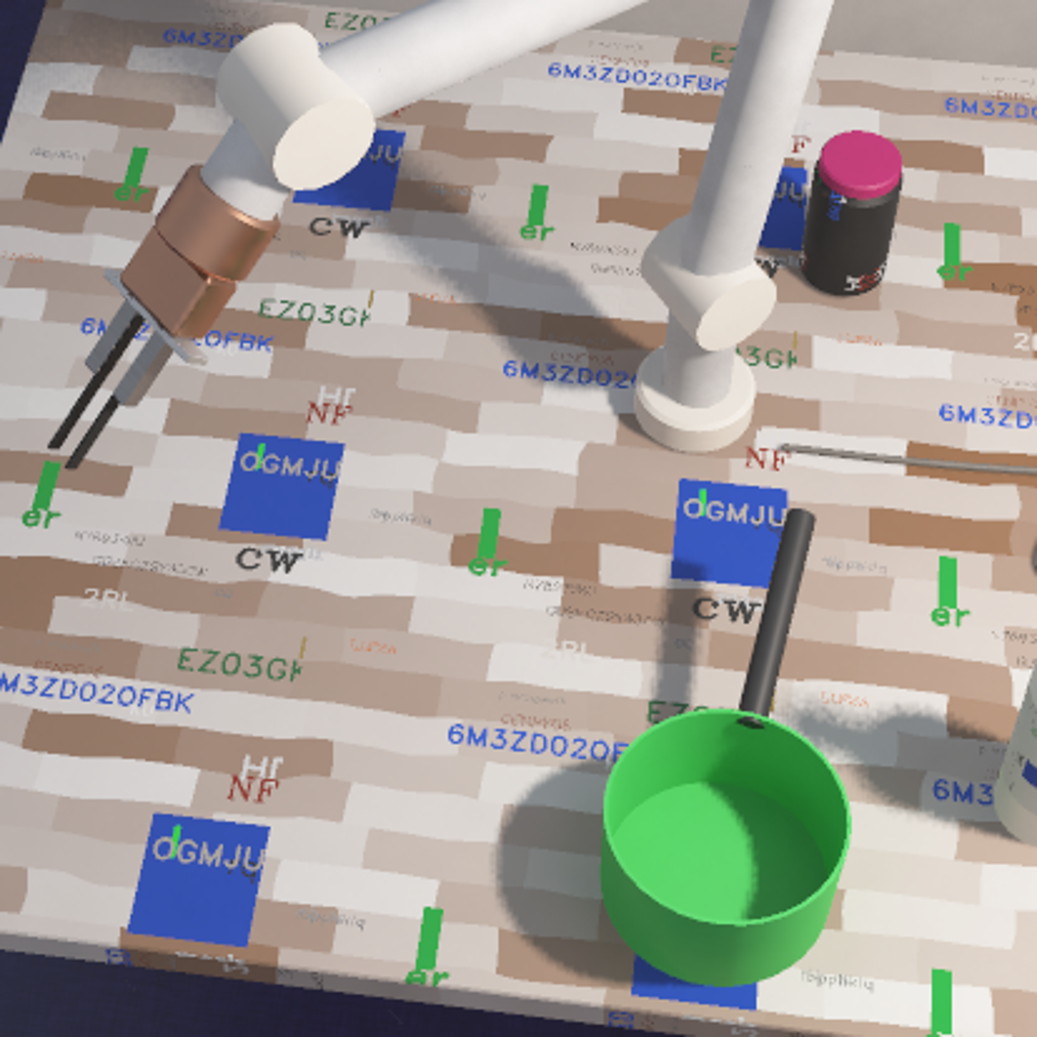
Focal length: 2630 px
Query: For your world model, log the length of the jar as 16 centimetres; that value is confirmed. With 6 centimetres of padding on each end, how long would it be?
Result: 28 centimetres.
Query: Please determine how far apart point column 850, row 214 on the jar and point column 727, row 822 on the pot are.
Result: 60 centimetres.
